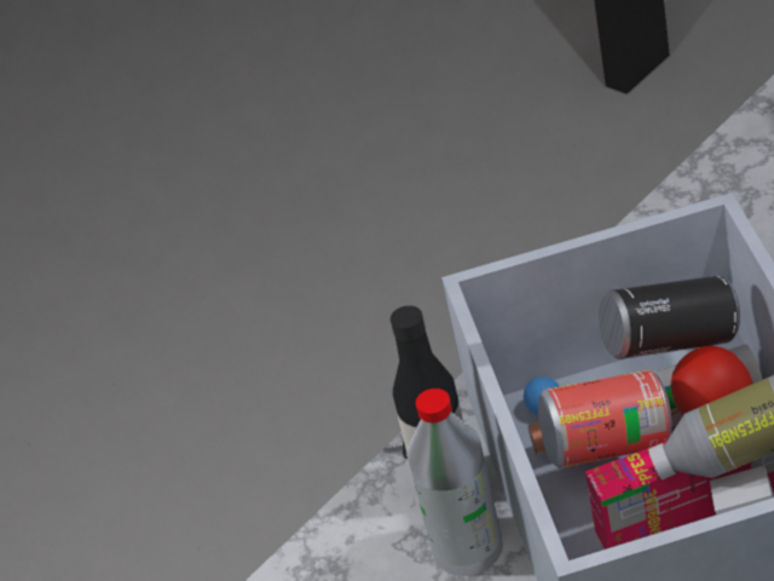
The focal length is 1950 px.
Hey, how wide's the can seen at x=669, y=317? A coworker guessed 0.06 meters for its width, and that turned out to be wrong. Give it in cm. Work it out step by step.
Distance from the camera ≈ 184.1 cm
Edge pixels: (664, 283), (674, 350)
Size in pixels = √((674 - 664)² + (350 - 283)²) = 68 px
Real size = distance from the camera × size in pixels / focal length = 184.1 × 68 / 1950 = 6.4 cm
